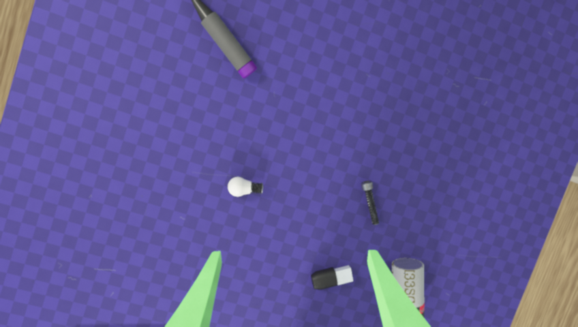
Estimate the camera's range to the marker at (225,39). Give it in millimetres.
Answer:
roughly 351 millimeters
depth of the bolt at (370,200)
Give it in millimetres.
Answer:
roughly 401 millimeters
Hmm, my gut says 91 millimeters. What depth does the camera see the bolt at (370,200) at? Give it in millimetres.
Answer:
roughly 401 millimeters
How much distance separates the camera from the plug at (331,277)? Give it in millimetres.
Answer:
roughly 400 millimeters
